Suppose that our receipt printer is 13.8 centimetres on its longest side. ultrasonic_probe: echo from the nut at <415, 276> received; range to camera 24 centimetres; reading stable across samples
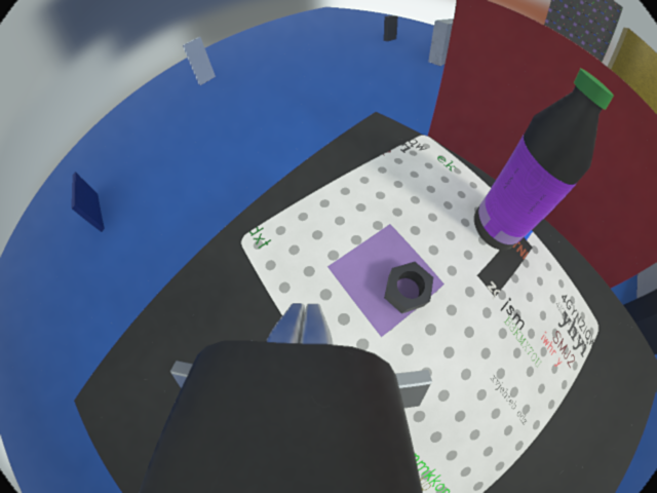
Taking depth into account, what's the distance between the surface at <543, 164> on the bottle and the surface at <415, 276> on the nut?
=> 16.6 centimetres
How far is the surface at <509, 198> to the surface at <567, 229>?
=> 62 centimetres
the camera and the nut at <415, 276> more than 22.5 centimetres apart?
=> Yes.
